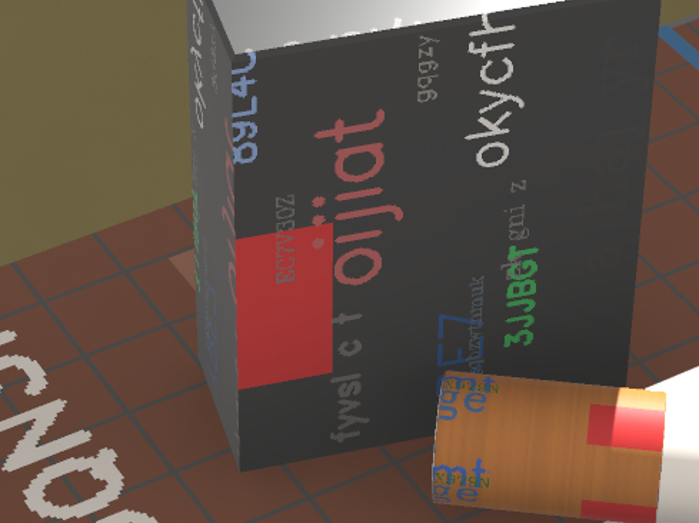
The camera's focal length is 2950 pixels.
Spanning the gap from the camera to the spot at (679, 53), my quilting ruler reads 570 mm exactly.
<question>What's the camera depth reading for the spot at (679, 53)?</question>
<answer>570 mm.</answer>
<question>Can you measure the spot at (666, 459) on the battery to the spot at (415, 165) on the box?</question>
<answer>Approx. 61 mm.</answer>
